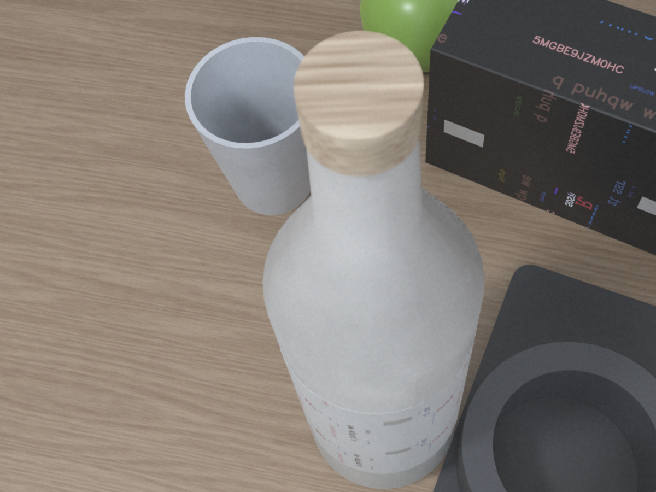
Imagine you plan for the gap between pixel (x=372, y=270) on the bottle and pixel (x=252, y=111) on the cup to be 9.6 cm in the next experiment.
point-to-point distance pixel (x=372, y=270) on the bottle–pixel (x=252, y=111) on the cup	27.8 cm.
